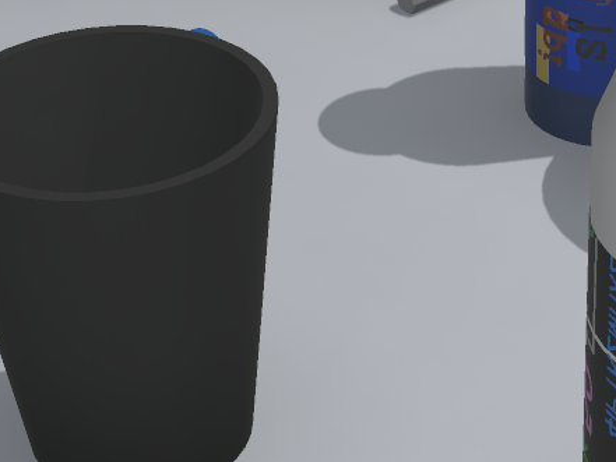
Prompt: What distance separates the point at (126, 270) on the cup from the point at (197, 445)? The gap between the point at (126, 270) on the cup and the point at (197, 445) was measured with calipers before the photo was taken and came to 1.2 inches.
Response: 1.2 inches

